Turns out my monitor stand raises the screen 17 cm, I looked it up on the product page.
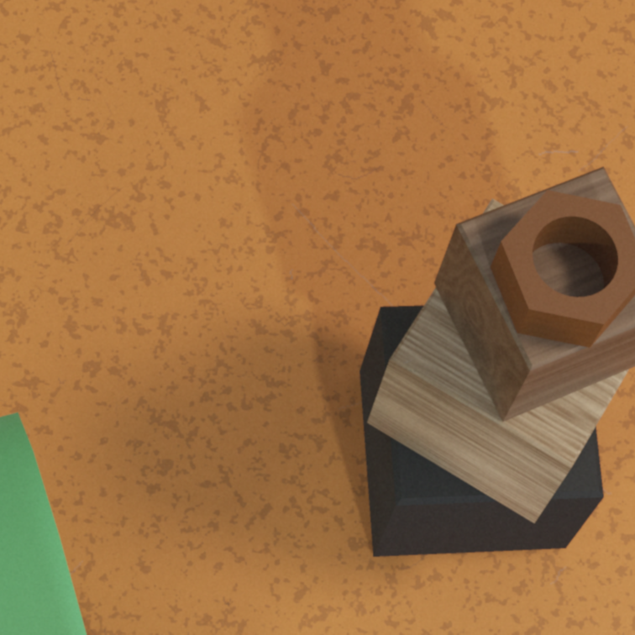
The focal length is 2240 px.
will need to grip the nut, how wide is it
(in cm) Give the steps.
Depth ≈ 44.0 cm
Edges: (515, 329), (621, 207)
Size in the image = √((621 - 515)² + (329 - 207)²) = 162 px
Actual size = depth · size in the image / focal length = 44.0 · 162 / 2240 = 3.2 cm
